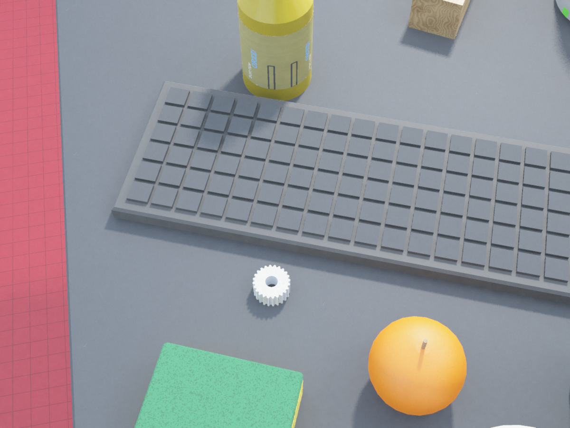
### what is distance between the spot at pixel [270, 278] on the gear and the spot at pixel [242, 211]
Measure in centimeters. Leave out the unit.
5.6

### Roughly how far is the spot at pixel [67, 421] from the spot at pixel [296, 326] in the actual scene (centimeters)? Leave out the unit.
106.1

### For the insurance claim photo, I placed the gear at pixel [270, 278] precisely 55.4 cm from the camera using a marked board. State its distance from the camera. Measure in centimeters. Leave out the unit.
55.4

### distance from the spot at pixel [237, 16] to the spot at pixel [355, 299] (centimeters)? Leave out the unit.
29.7

